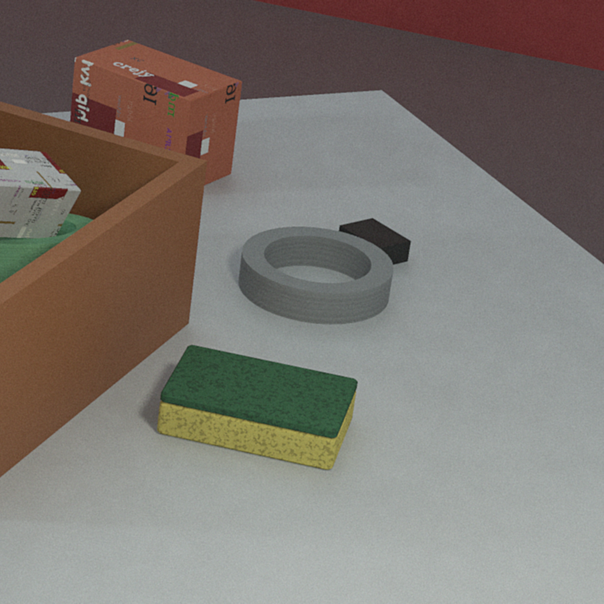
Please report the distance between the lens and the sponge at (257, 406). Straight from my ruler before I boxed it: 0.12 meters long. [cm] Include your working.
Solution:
Physical span = 12.0 cm (given)
Edge pixels: (164, 386), (349, 426)
Span in pixels = sqrt((349 - 164)**2 + (426 - 386)**2) = 189 px
Focal length ~ 2190 px
Depth = focal length * physical span / span in pixels = 2190 * 12.0 / 189 = 139.0 cm
